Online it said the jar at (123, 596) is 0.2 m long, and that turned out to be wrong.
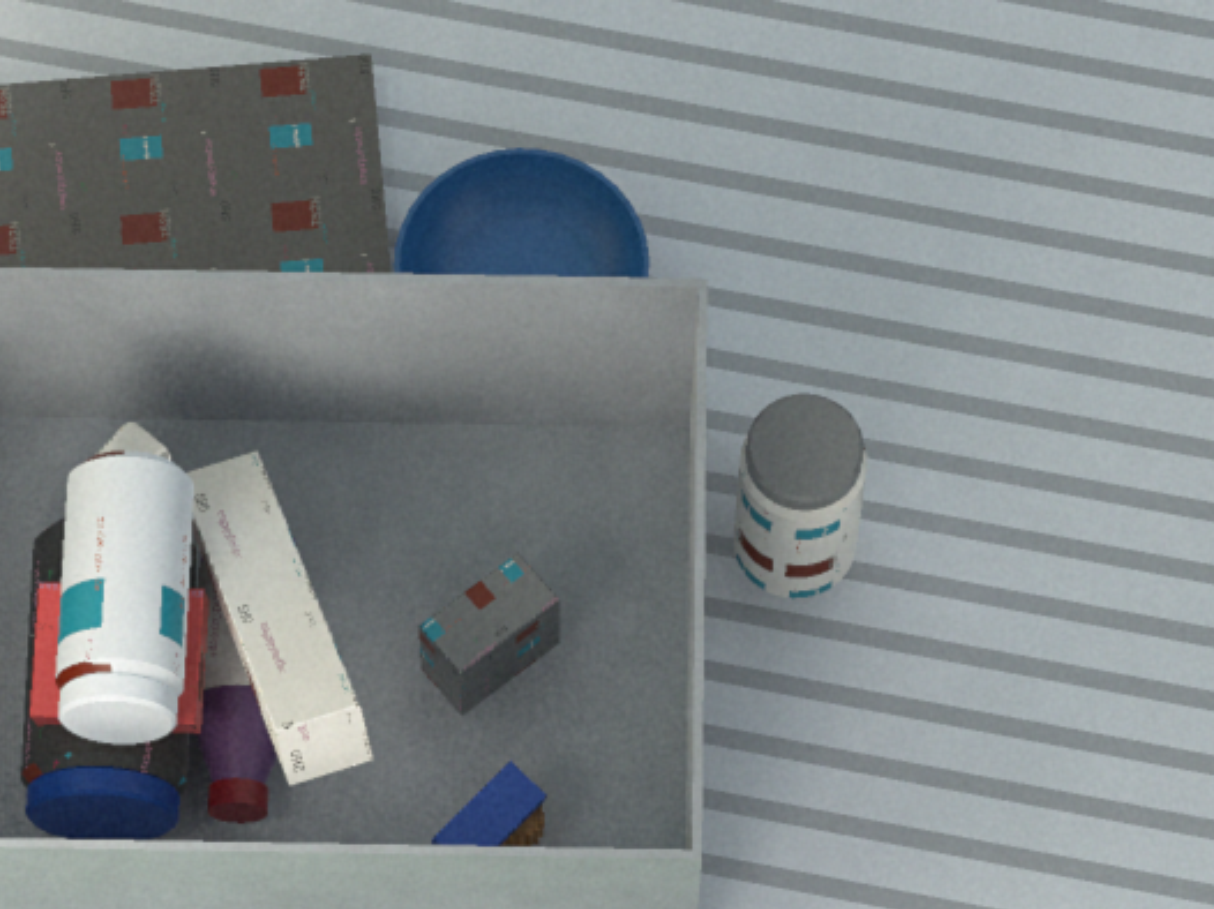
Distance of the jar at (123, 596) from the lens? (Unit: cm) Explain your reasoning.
Physical size ≈ 14.3 cm
Endpoints: (116, 742), (131, 449)
Size in the image = √((131 - 116)² + (742 - 449)²) = 293 px
Focal length ≈ 5410 px
Depth = focal length · physical size / size in the image = 5410 · 14.3 / 293 = 264.0 cm
